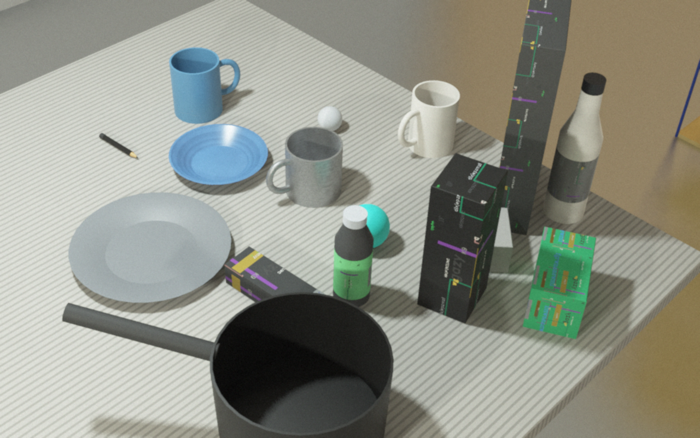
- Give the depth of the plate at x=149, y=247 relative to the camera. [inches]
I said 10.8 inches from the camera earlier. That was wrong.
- Depth: 52.1 inches.
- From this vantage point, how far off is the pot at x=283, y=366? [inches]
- Looks like 46.2 inches.
